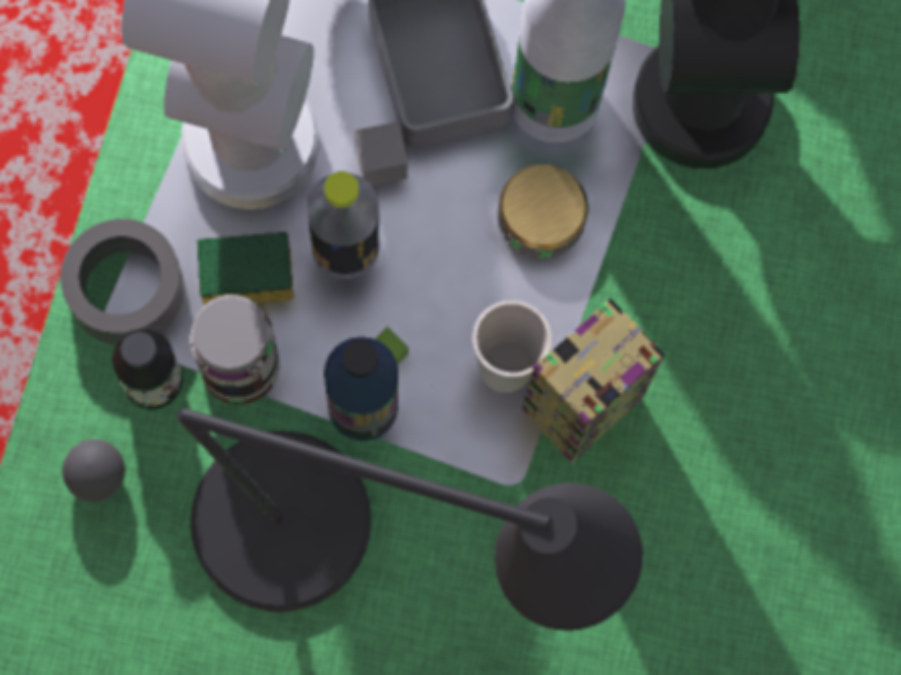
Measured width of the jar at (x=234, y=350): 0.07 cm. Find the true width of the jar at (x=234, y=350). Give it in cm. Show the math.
0.07 cm can't be right, so I'll go by the picture.
Distance from the camera ~ 175.7 cm
Edges: (196, 362), (273, 337)
Size in the image = sqrt((273 - 196)**2 + (362 - 337)**2) = 81 px
Focal length ~ 2010 px
Actual size = distance from the camera * size in the image / focal length = 175.7 * 81 / 2010 = 7.1 cm
